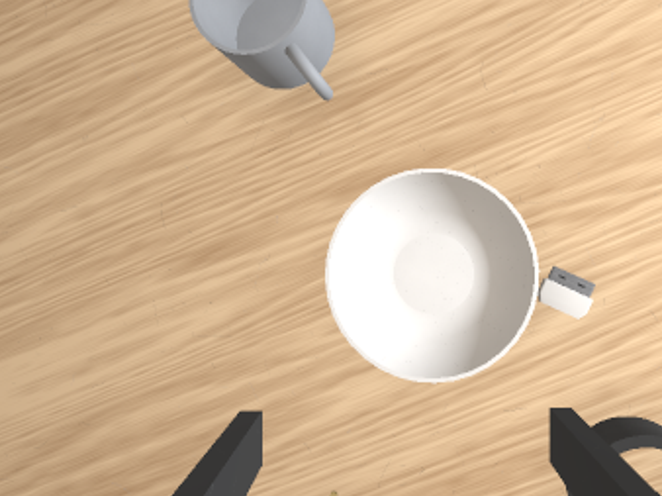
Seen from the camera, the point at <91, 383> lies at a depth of 503 mm.
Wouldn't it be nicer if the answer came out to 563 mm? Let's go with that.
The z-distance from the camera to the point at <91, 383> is 503 mm.
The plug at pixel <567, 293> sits 402 mm from the camera.
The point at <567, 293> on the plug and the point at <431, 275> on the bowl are 100 mm apart.
